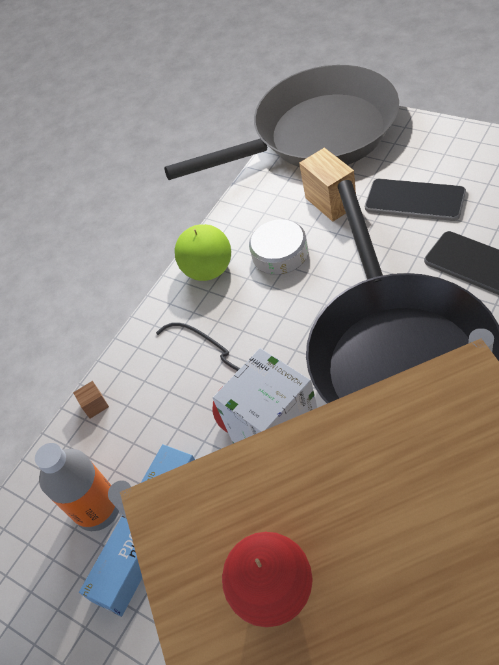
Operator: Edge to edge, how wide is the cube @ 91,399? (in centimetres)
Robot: 3.1
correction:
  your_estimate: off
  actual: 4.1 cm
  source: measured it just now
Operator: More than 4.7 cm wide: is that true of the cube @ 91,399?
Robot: No.
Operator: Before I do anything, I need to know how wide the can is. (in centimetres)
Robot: 10.8
